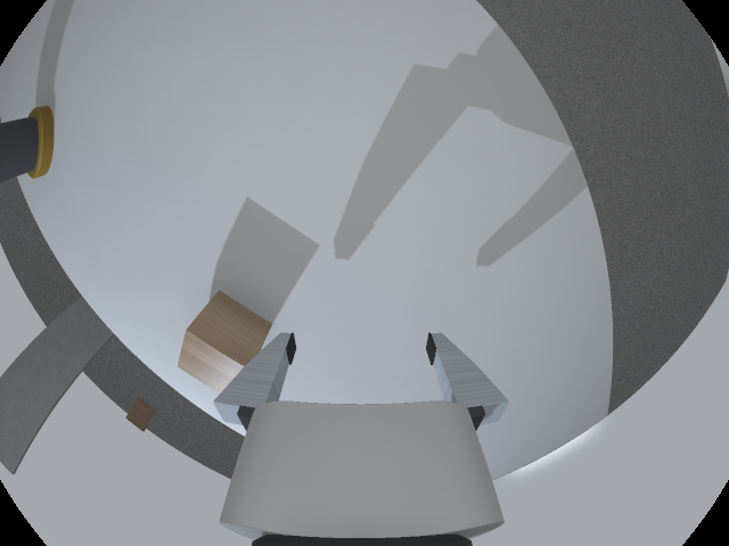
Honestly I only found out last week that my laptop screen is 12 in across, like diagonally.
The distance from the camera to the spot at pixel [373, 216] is 6 in.
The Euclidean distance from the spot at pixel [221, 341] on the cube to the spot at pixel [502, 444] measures 17 in.
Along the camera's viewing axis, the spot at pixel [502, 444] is 13 in out.
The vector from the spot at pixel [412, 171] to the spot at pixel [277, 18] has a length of 5 in.
